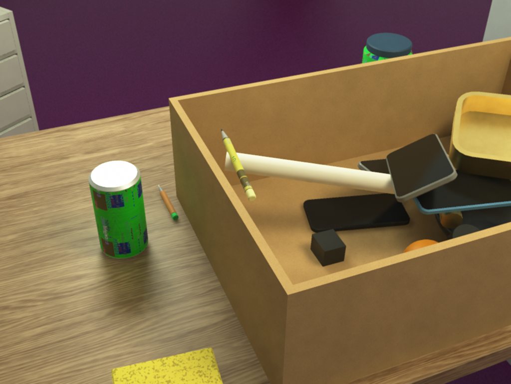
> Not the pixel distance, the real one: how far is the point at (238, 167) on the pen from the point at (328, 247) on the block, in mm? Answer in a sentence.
They're about 162 millimetres apart.
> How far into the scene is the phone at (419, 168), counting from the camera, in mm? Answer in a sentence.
It's 813 millimetres away.
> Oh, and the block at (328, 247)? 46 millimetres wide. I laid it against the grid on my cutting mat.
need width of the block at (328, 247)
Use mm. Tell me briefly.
46 millimetres wide.
